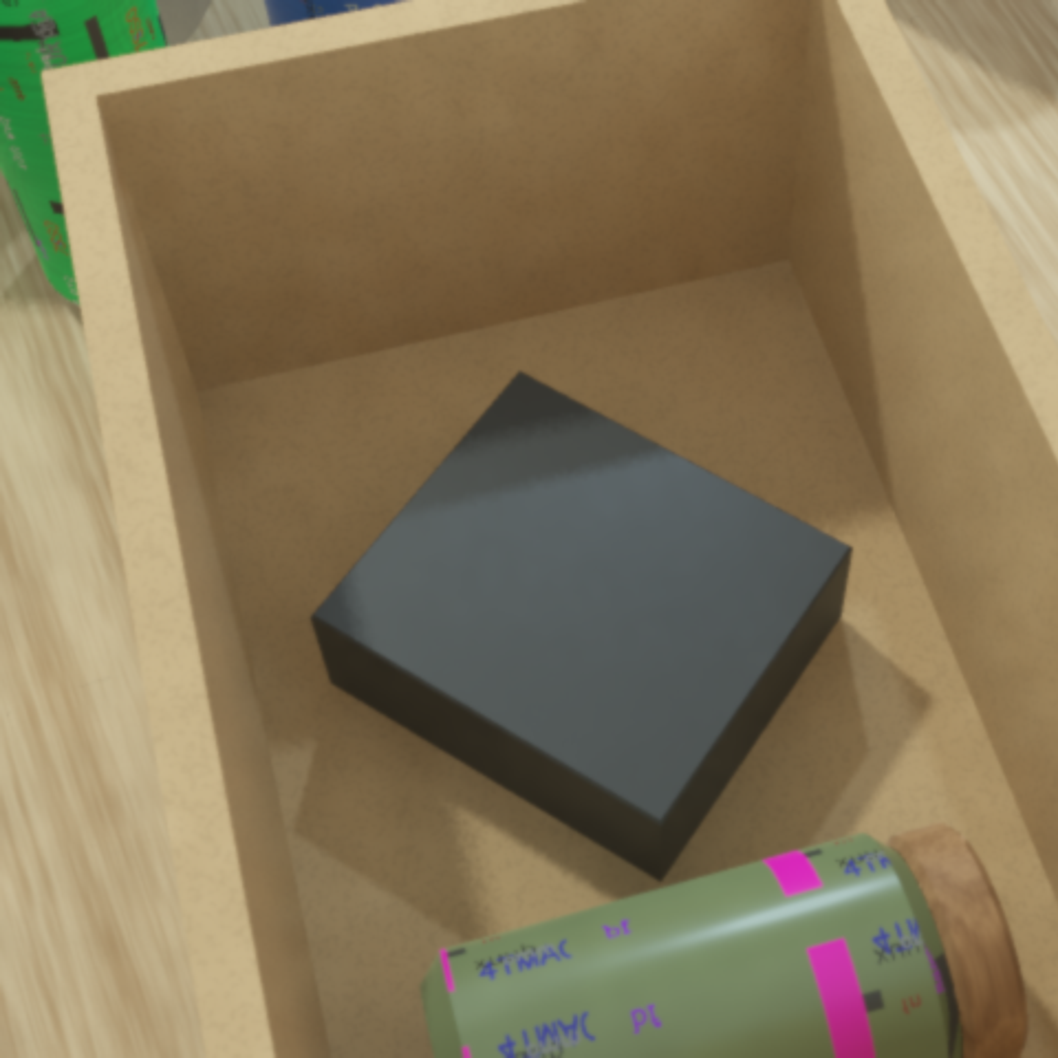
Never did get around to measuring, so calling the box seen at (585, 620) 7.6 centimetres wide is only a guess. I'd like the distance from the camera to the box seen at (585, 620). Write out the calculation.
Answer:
True size ≈ 10.6 cm
Endpoints: (407, 504), (767, 722)
Apparent size = sqrt((767 - 407)^2 + (722 - 504)^2) = 421 px
Focal length ≈ 1920 px
Distance from the camera = focal length * true size / apparent size = 1920 * 10.6 / 421 = 48.3 cm
